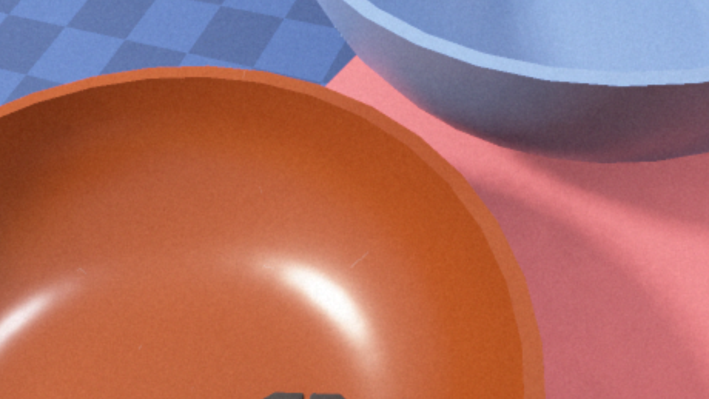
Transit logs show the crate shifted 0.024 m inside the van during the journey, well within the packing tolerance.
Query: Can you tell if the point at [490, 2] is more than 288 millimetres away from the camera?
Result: no
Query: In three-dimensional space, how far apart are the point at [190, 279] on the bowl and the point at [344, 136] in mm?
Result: 44
